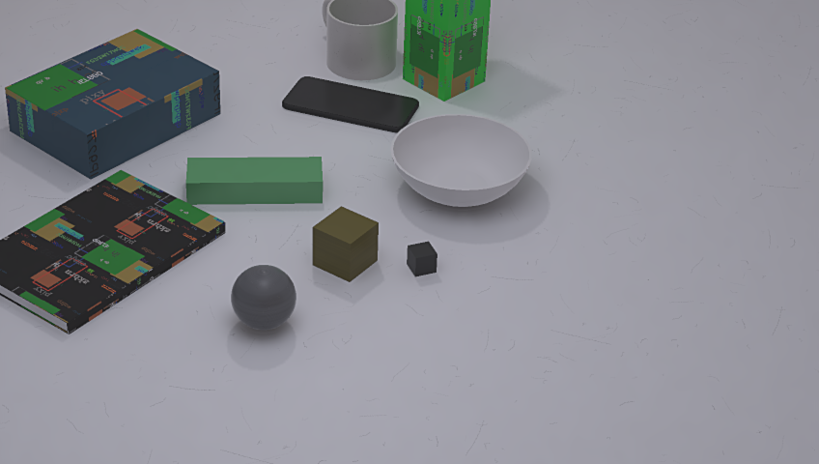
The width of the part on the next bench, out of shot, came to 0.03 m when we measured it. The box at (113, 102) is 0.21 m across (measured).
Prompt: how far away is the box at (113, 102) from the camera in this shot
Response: around 1.87 m

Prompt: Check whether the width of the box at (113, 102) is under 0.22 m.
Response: yes

